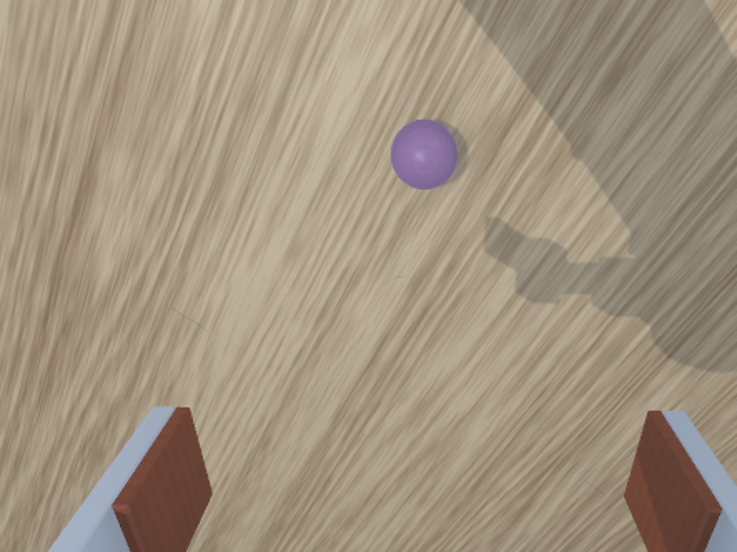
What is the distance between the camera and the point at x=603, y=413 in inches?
~15.8 inches.

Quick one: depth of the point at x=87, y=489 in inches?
~18.4 inches.

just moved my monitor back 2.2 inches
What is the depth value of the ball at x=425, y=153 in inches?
~11.2 inches.

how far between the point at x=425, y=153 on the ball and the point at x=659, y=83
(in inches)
~5.9 inches.

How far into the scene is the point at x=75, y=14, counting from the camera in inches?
~12.1 inches.

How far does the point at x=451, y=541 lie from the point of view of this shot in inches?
~18.8 inches.

